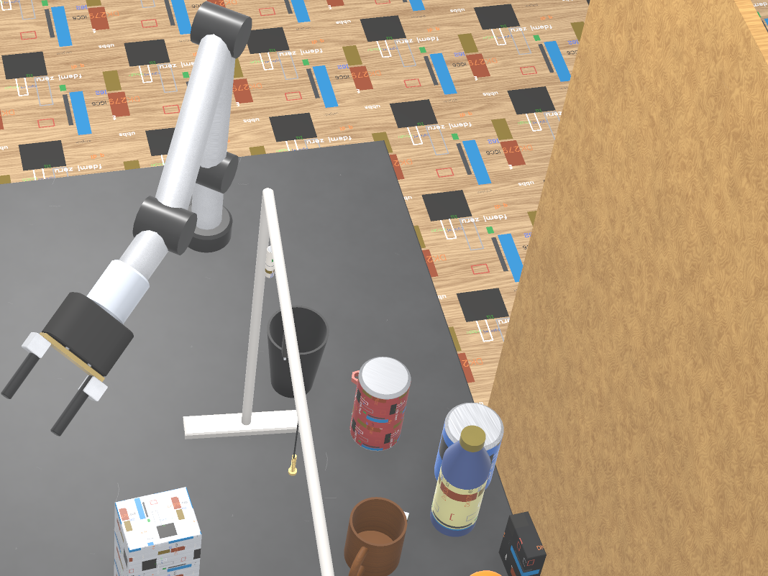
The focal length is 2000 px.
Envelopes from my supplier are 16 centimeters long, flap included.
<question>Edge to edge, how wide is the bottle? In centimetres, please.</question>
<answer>about 6 centimetres</answer>
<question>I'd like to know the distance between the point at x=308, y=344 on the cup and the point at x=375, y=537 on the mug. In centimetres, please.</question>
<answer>about 28 centimetres</answer>
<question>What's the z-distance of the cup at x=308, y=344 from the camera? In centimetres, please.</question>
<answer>about 262 centimetres</answer>
